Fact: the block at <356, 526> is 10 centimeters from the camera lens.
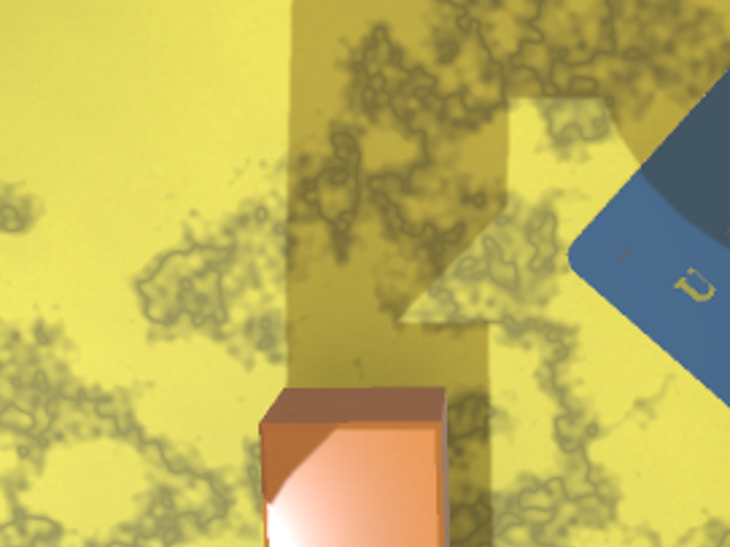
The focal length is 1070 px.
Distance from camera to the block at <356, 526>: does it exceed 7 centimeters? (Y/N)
Y
